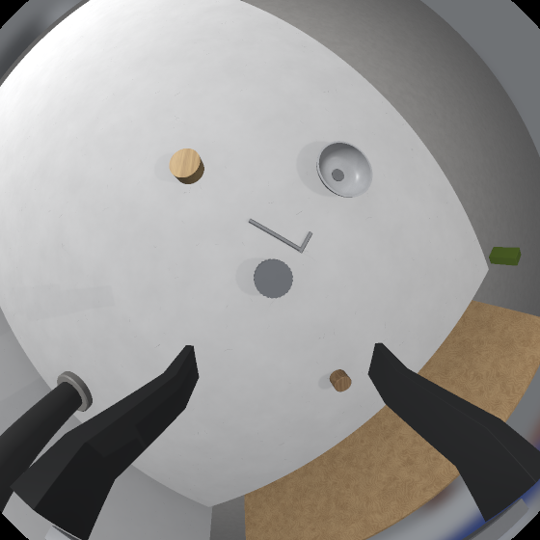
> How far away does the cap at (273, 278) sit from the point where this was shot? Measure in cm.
28.9 cm
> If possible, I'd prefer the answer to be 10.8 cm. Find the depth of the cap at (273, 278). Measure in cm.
28.9 cm
